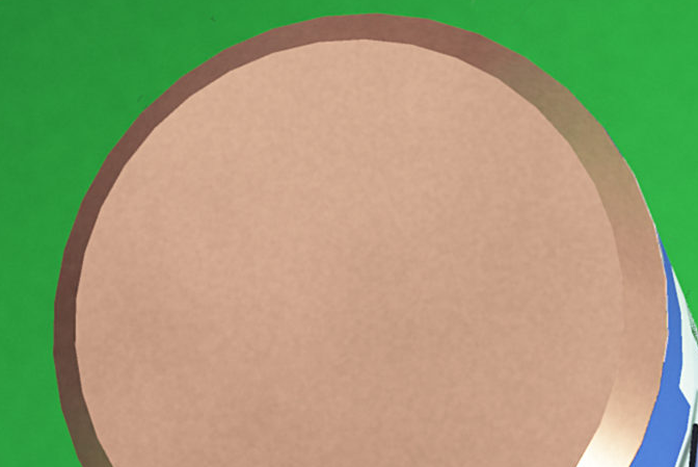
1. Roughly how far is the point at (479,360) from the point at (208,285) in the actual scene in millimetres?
30 millimeters
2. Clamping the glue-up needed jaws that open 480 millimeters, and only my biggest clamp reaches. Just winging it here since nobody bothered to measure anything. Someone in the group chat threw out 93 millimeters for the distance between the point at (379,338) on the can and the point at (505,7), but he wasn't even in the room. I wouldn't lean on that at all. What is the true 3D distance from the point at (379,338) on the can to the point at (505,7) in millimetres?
312 millimeters
